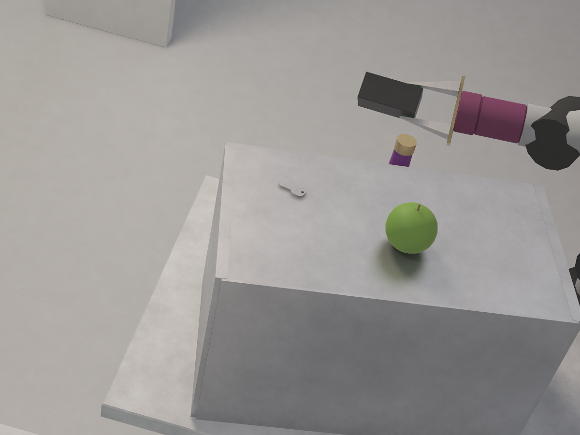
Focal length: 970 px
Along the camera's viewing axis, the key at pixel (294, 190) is 1.31m out.
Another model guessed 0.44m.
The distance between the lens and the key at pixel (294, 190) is 1.31m.
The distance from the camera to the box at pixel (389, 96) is 1.69m.
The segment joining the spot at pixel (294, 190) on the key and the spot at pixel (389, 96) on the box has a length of 0.45m.
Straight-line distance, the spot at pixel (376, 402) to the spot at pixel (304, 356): 0.14m.
